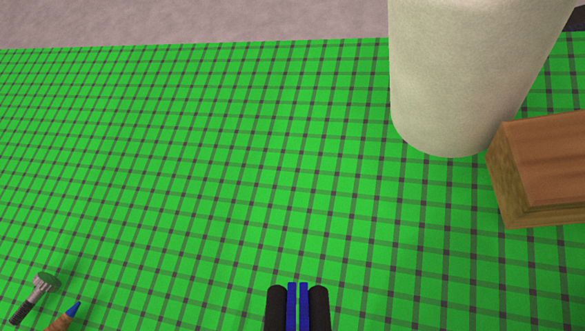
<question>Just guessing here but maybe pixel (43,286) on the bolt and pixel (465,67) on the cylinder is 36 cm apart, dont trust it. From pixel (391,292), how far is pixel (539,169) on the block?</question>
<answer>6.5 cm</answer>
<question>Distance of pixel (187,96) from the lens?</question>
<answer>20.2 cm</answer>
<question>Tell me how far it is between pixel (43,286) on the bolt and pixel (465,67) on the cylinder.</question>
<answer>19.2 cm</answer>
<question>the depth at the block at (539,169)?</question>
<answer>10.8 cm</answer>
